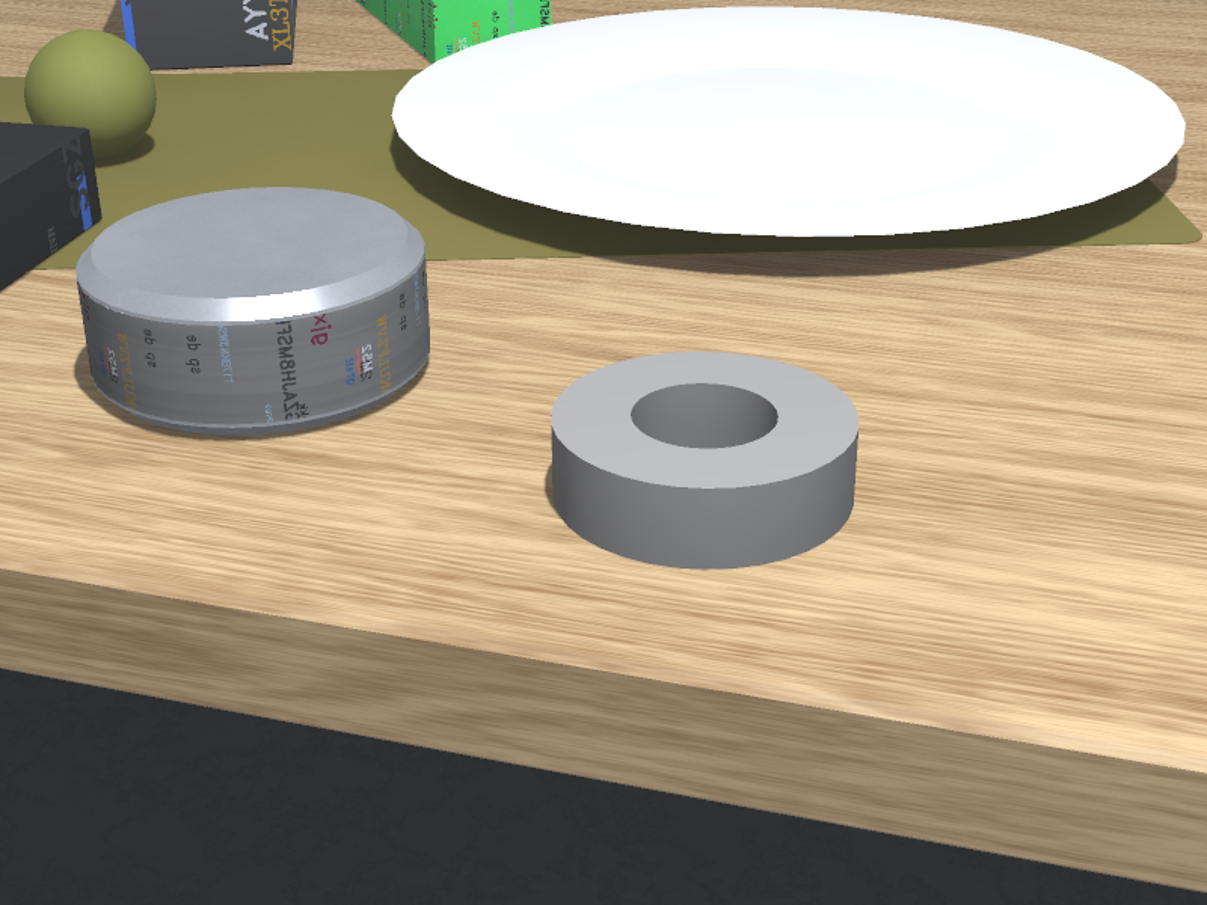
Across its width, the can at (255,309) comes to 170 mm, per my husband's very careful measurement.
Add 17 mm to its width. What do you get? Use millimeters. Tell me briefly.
That comes to 187 mm.

